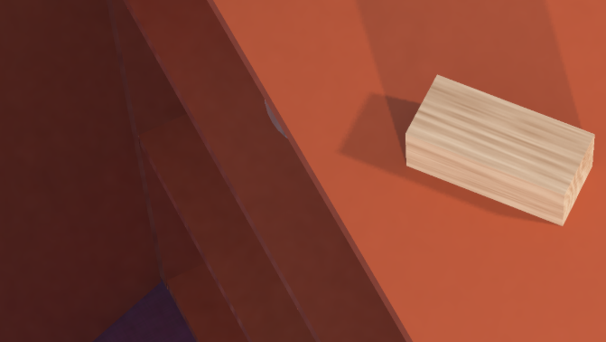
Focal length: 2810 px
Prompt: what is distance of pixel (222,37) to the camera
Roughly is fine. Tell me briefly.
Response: It's about 144 cm away.

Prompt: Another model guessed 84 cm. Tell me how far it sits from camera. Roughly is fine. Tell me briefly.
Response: The camera is 144 cm from pixel (222,37).

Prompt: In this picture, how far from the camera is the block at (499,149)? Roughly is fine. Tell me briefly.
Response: 116 cm or so.

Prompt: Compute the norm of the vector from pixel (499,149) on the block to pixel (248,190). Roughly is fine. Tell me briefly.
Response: About 25 cm apart.

